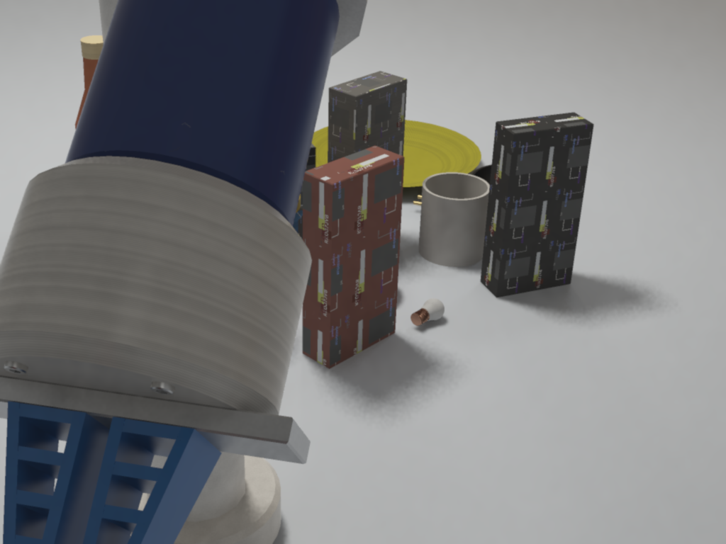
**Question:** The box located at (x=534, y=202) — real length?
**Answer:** 190 mm

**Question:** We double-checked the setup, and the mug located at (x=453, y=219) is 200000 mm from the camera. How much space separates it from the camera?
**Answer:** I think there's been a mix-up: it looks like 1122 mm, not 200000 mm.

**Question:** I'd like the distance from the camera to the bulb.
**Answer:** 1030 mm

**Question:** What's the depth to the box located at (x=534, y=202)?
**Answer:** 1051 mm

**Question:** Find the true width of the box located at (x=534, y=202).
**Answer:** 99 mm

